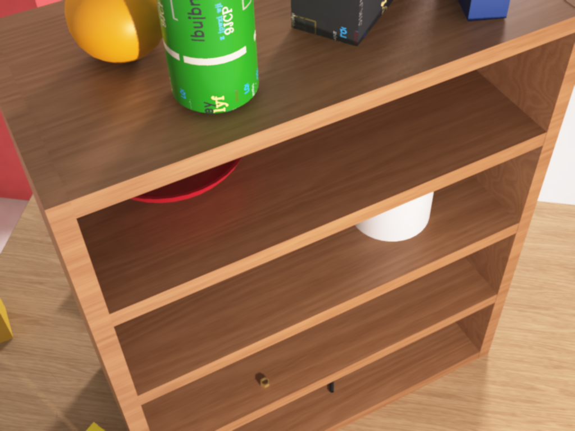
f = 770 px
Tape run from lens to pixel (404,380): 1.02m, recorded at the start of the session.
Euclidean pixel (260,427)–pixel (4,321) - 0.39m
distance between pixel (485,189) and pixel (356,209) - 0.26m
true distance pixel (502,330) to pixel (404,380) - 0.17m
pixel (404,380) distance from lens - 1.02m
